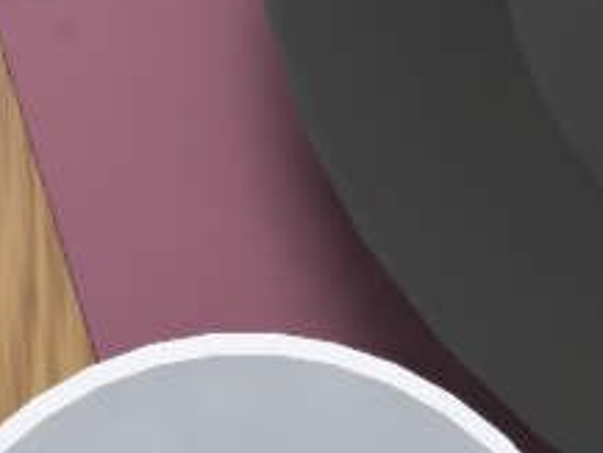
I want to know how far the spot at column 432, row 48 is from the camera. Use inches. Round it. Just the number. 10
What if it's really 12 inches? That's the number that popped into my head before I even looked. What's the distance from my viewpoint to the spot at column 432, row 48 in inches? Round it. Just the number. 10
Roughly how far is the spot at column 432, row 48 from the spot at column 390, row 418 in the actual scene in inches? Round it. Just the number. 3
